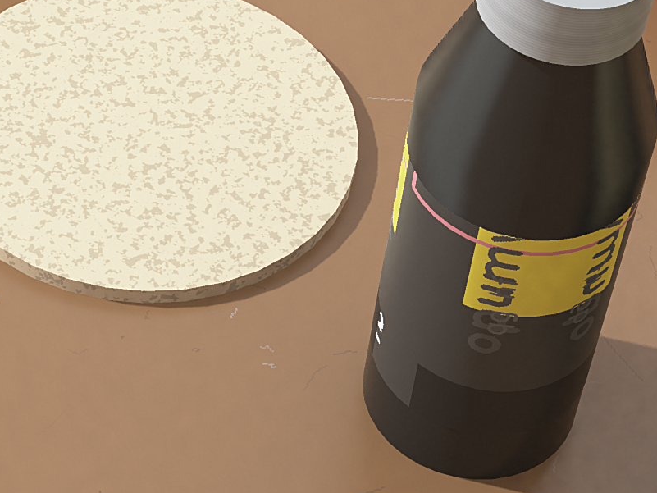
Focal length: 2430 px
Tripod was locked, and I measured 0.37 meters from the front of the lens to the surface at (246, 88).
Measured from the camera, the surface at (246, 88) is 0.37 meters away.
